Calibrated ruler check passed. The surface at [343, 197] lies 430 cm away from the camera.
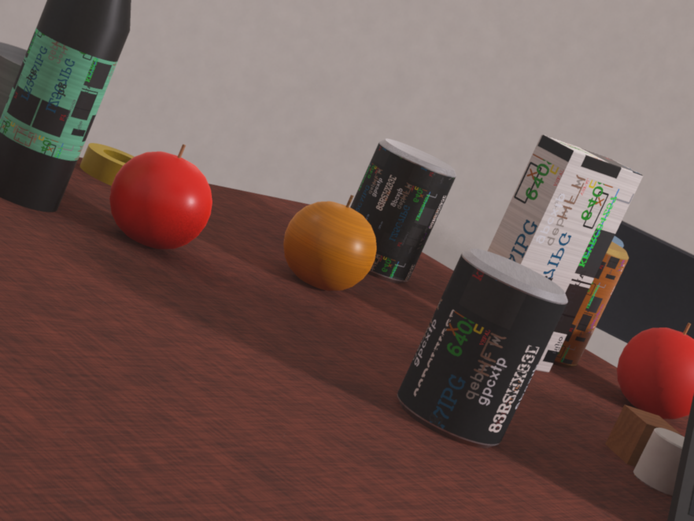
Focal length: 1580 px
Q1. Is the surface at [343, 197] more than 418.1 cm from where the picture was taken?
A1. yes

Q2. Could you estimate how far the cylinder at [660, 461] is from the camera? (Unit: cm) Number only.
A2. 113.5

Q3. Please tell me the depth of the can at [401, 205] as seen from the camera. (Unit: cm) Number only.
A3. 141.4

